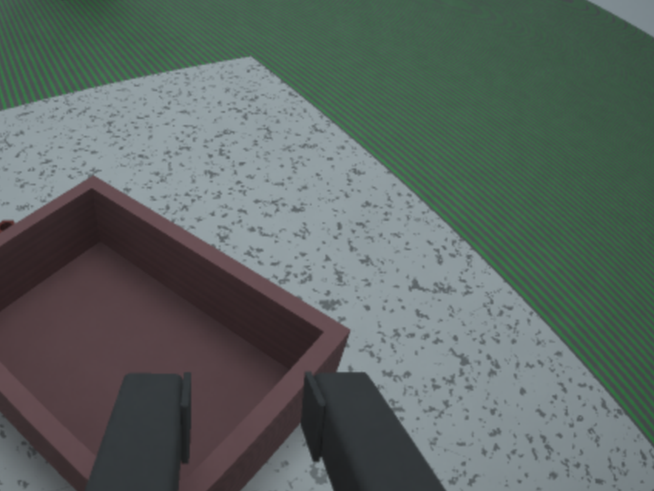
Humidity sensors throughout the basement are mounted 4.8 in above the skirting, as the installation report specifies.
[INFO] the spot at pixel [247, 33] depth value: 87.2 in
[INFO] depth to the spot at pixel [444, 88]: 81.5 in
